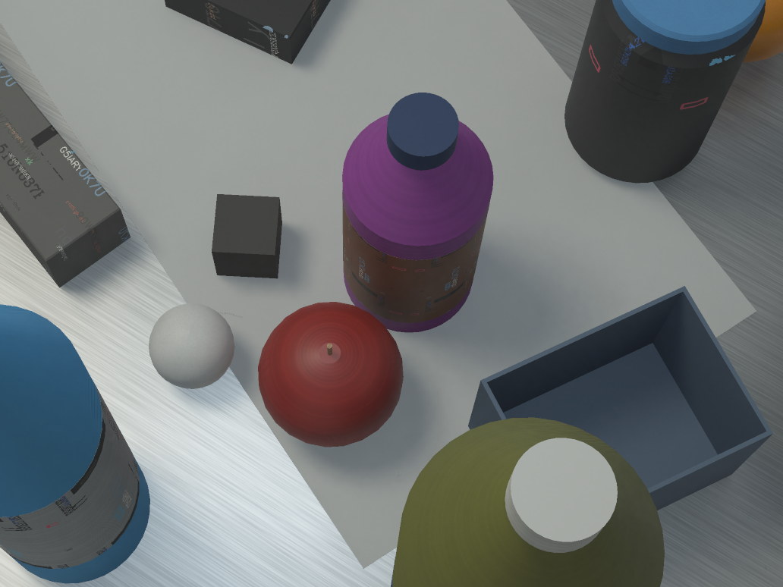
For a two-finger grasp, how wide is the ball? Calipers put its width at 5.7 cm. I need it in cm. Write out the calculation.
Real size ≈ 5.7 cm (given)
So the width is 5.7 cm.
